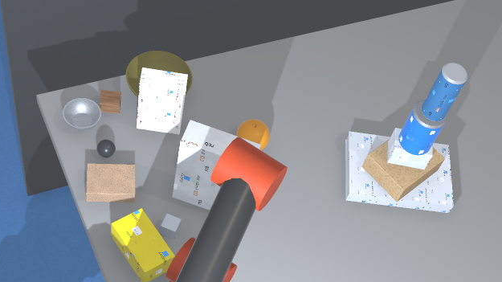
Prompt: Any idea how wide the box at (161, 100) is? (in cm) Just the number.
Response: 9

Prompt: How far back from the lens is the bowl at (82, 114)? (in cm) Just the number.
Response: 190

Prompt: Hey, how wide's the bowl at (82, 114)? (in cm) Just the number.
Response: 8

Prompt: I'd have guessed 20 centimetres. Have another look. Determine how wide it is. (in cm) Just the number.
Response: 8

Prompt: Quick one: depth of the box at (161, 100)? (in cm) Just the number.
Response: 182

